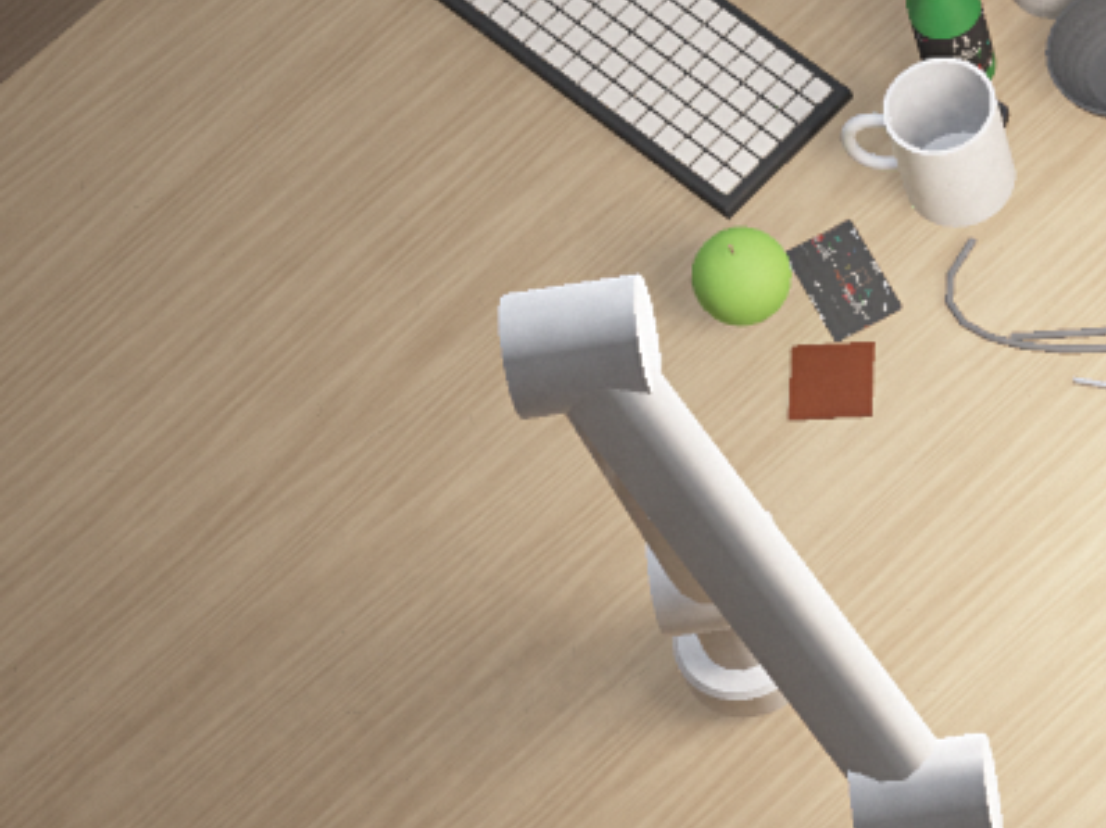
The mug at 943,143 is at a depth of 357 centimeters.
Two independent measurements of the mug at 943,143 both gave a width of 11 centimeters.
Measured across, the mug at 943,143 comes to 11 centimeters.
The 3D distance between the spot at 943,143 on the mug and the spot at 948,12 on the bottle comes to 10 centimeters.
